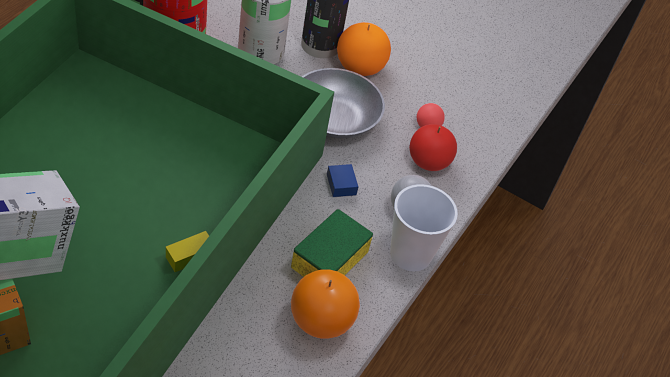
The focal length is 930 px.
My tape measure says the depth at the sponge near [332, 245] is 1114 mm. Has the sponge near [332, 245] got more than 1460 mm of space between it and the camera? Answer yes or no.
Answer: no
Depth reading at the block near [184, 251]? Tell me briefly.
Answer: 1097 mm from the camera.
